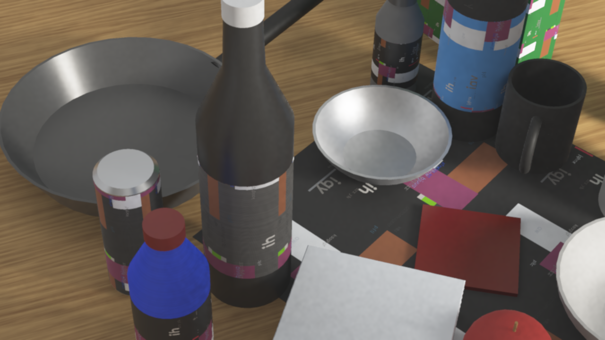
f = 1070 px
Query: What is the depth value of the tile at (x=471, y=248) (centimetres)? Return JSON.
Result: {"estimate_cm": 97.5}
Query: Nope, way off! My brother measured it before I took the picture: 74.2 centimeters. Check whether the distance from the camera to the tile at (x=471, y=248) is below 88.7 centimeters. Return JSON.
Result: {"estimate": true}
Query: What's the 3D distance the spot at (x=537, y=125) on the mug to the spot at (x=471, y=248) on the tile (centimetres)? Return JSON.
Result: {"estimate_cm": 9.9}
